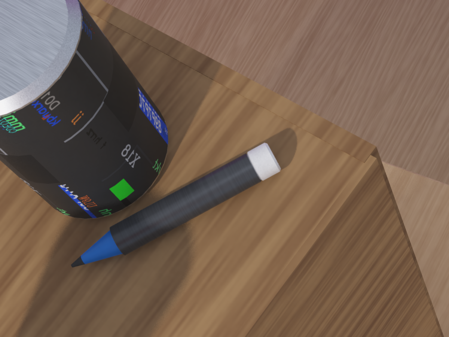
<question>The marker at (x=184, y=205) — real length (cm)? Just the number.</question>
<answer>11.1</answer>
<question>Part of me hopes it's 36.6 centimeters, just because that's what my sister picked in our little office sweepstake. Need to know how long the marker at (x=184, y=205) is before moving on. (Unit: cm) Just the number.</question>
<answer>11.1</answer>
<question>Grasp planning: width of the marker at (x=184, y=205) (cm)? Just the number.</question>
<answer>1.5</answer>
